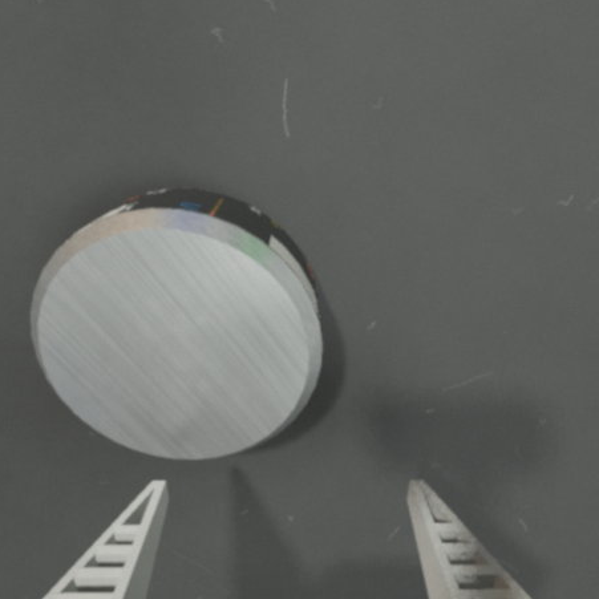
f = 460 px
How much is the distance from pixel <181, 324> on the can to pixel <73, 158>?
Approx. 6.4cm
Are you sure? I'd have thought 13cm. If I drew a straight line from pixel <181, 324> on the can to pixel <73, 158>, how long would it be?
Approx. 6.4cm
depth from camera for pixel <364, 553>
Approx. 21.9cm
